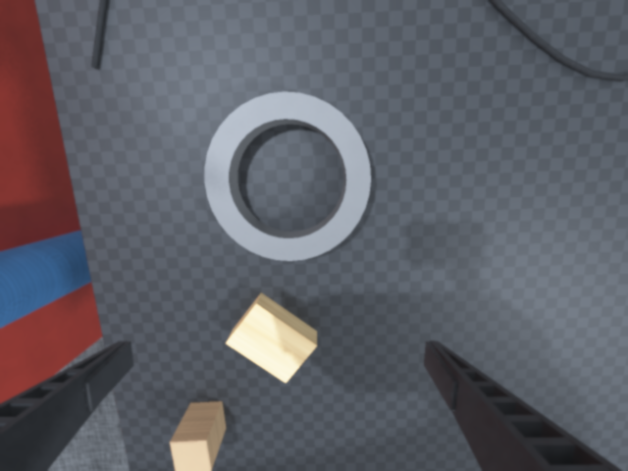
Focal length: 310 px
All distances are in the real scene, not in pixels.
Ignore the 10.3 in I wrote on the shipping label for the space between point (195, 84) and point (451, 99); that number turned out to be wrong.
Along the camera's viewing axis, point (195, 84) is 8.4 in out.
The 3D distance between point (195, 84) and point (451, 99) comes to 6.9 in.
